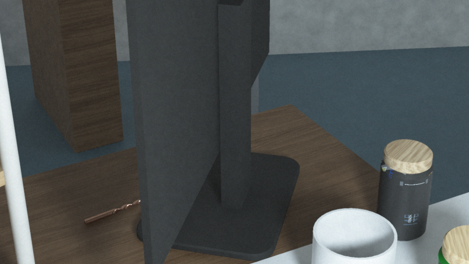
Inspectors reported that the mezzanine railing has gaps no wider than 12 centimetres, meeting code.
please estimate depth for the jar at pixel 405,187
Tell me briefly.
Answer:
Around 91.6 centimetres.
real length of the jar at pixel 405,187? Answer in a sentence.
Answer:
I'd put the jar at pixel 405,187 at 12 centimetres.
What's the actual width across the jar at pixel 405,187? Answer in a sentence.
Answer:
I'd say 5.9 centimetres.
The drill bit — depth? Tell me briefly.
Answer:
Maybe 100.8 centimetres.
